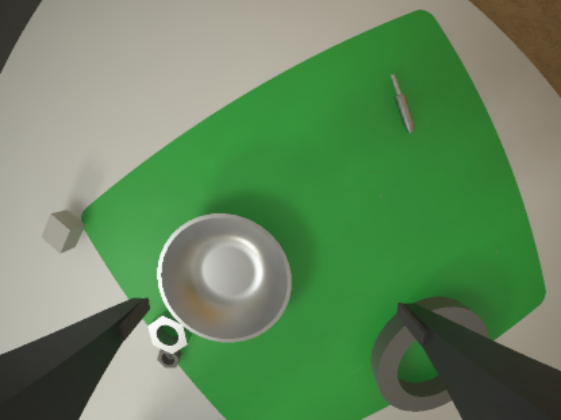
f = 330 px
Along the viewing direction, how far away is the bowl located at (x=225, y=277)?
25.8 cm

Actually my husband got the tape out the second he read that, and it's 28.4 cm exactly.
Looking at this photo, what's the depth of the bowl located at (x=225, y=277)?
28.4 cm

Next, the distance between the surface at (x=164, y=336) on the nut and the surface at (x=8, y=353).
23.1 cm

